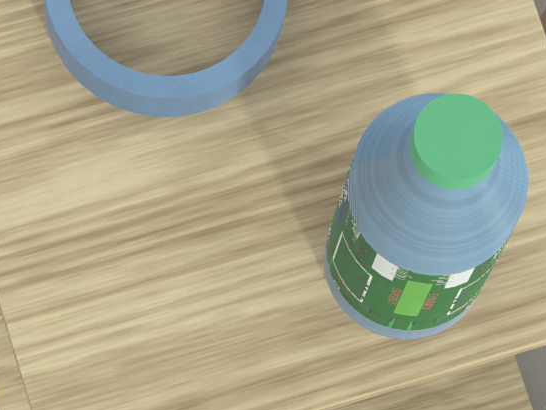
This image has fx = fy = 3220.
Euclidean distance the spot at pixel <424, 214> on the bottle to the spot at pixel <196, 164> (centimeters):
16
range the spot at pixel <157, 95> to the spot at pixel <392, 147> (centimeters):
15
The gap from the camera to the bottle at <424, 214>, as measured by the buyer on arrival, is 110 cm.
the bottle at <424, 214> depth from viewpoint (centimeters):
110
